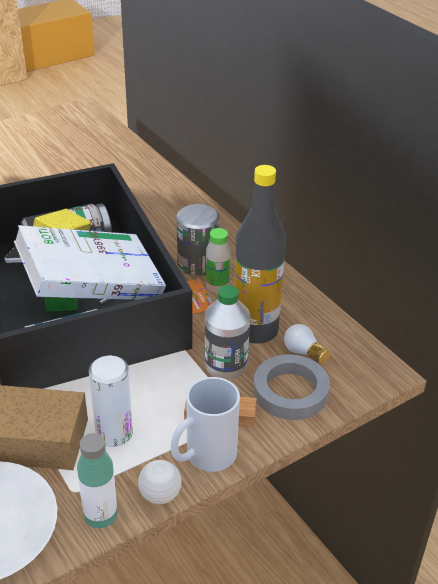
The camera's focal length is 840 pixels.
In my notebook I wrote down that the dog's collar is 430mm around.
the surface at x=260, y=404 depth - 1245mm
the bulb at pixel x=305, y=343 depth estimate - 1304mm
